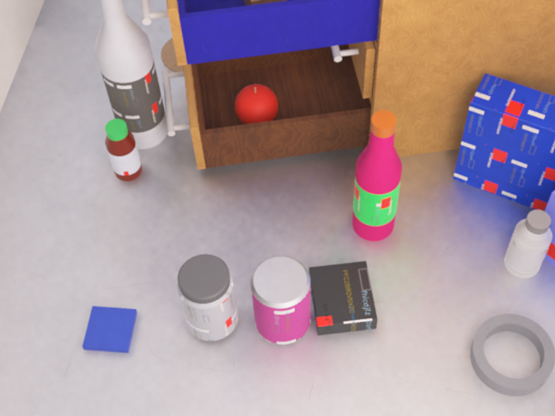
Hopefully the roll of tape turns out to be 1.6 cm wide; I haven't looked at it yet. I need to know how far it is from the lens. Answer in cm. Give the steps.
True span ≈ 10.1 cm
Edges: (474, 338), (551, 371)
Apparent span = √((551 - 474)² + (371 - 338)²) = 84 px
Focal length ≈ 850 px
Depth = focal length × true span / apparent span = 850 × 10.1 / 84 = 102.2 cm
